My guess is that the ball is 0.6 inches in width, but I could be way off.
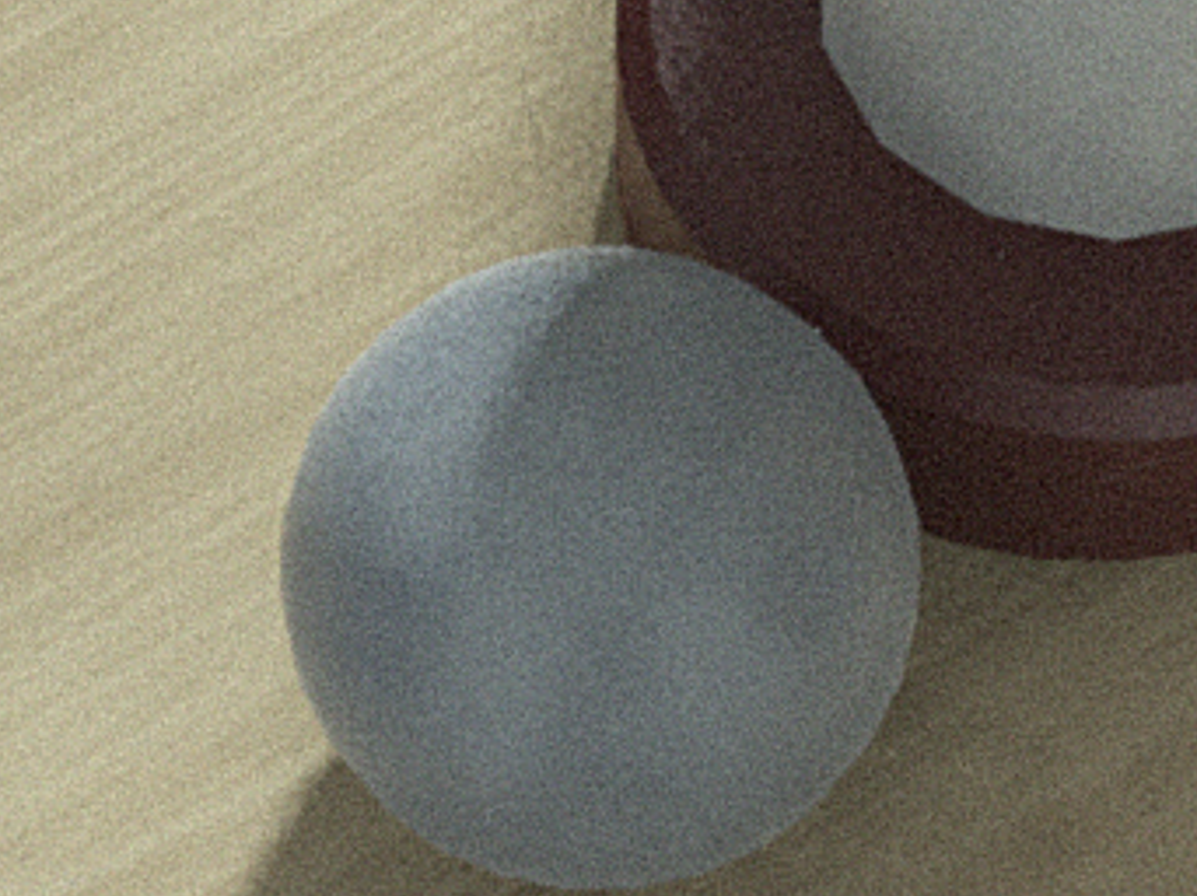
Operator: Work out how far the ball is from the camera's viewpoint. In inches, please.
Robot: 15.8
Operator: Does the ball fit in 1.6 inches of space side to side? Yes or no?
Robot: No
